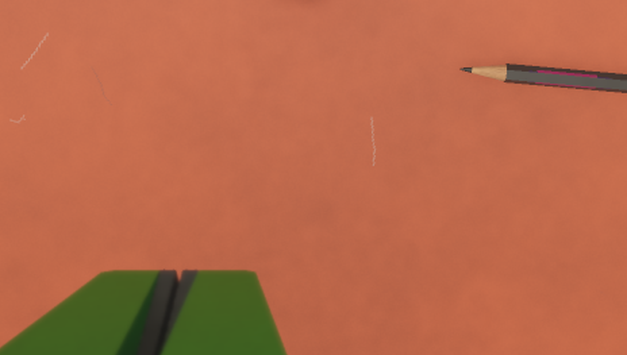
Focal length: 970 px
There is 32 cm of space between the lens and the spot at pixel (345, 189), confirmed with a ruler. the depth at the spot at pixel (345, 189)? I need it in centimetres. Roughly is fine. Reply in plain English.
Measured from the camera, the spot at pixel (345, 189) is 32 cm away.
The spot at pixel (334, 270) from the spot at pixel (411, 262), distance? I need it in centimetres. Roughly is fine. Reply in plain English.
Between the spot at pixel (334, 270) and the spot at pixel (411, 262), the distance is 3 cm.
